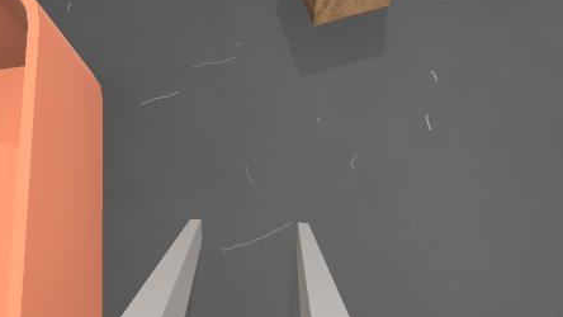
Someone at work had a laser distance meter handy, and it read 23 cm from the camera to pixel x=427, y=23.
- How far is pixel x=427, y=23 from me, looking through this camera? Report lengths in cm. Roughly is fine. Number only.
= 23
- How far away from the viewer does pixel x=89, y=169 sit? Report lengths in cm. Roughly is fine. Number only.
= 18
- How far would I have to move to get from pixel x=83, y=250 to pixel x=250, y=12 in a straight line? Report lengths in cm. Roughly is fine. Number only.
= 15
